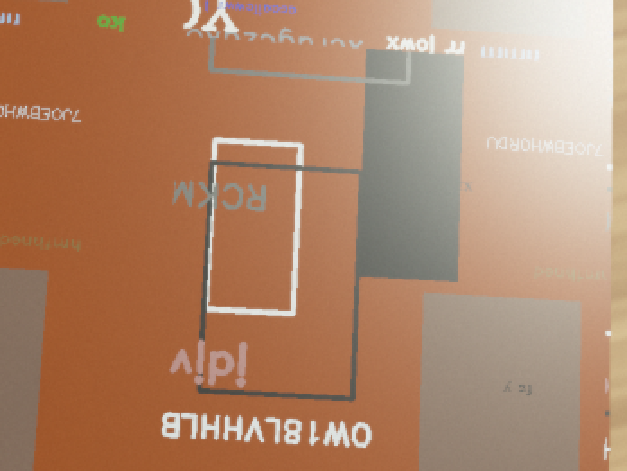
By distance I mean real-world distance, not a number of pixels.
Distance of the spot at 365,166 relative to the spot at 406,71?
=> 1.9 centimeters
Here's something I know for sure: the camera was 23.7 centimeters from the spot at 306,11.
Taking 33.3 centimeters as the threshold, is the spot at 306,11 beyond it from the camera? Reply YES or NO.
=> NO
